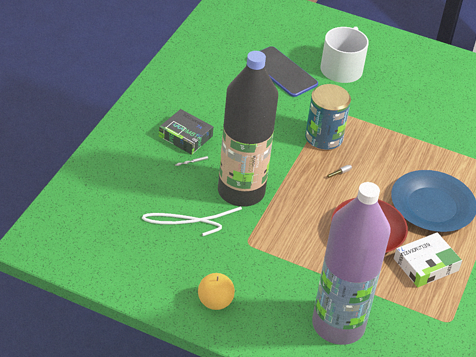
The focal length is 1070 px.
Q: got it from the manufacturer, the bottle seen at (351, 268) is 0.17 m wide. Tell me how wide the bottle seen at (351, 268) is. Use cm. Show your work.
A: Physical span: about 17.0 cm, as given
No estimate is needed, so the answer is 17.0 cm.
